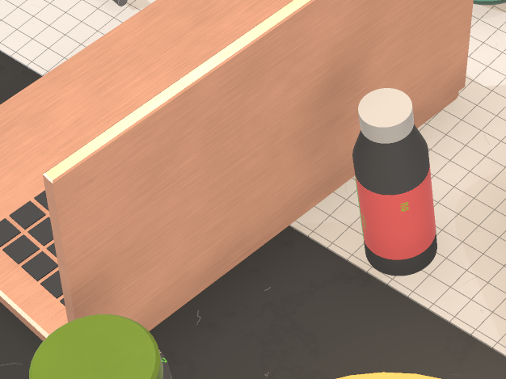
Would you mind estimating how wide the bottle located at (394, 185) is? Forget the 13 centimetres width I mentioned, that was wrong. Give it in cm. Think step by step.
Distance from the camera ≈ 117.5 cm
Endpoints: (356, 186), (430, 178)
Apparent size = √((430 − 356)² + (186 − 178)²) = 74 px
Focal length ≈ 2090 px
Actual size = distance from the camera × apparent size ÷ focal length = 117.5 × 74 ÷ 2090 = 4.2 cm
